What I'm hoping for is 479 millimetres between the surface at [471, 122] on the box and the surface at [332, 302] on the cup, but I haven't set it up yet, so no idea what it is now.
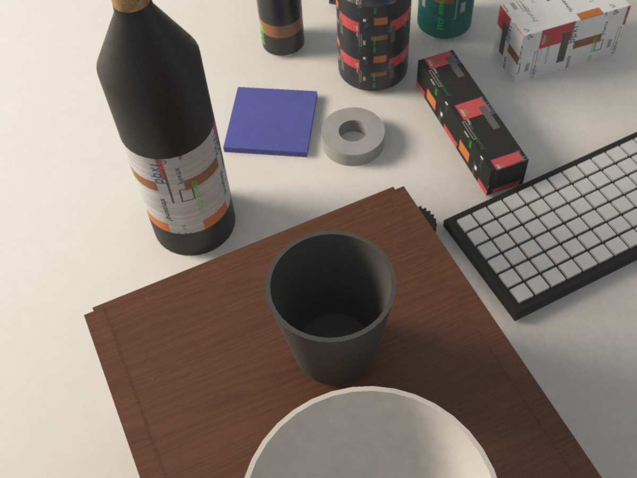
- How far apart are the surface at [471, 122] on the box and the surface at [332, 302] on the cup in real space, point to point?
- 401 millimetres
